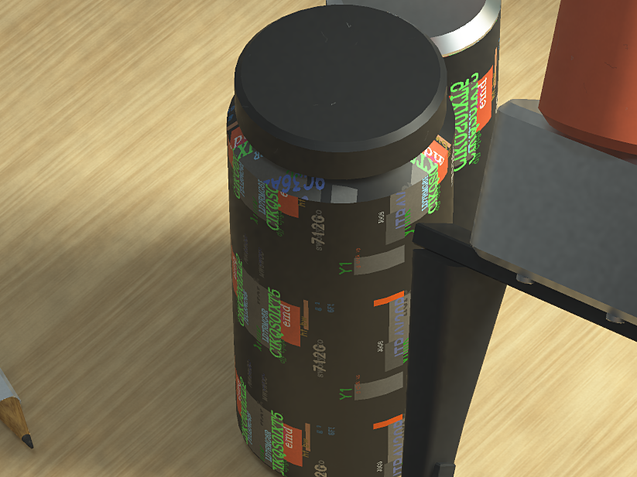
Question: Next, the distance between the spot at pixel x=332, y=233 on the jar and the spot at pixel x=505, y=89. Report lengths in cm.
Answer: 22.8 centimetres

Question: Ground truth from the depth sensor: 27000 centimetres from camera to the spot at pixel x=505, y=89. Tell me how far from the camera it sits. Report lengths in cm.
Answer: Roughly 131.8 centimetres. The 27000 centimetres figure must have the wrong number or unit.

